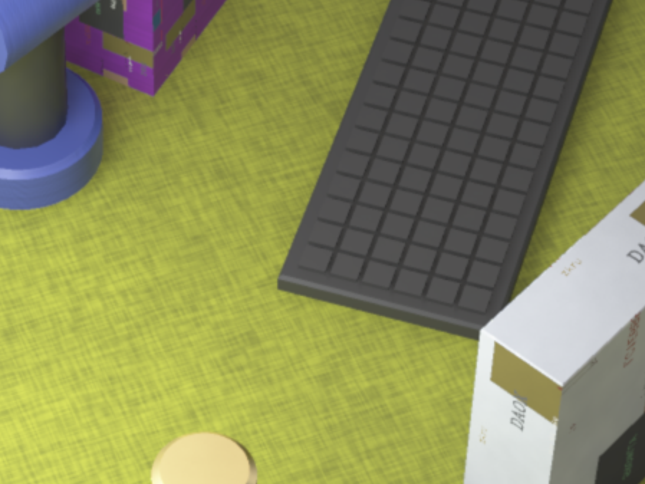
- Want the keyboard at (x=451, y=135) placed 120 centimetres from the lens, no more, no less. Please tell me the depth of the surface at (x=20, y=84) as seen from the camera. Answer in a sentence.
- Its depth is about 185 centimetres.
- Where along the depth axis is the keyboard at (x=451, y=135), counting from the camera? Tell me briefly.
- 193 centimetres from the camera.
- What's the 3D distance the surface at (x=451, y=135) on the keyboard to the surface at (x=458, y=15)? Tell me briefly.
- About 10 centimetres apart.
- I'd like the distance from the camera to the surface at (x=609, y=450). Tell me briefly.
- Roughly 172 centimetres.
